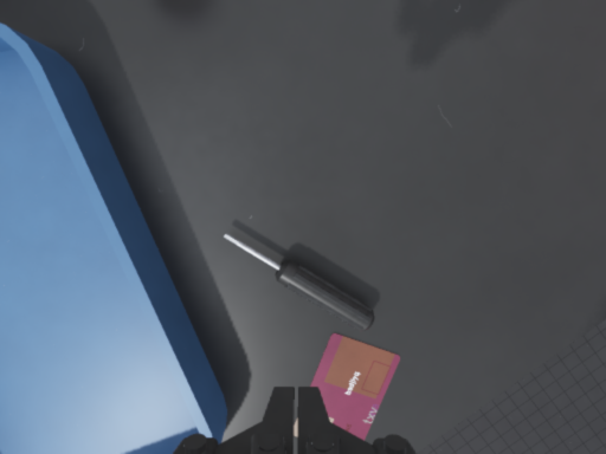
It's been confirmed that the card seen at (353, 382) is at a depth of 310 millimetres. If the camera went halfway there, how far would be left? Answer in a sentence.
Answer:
That comes to 155 millimetres.
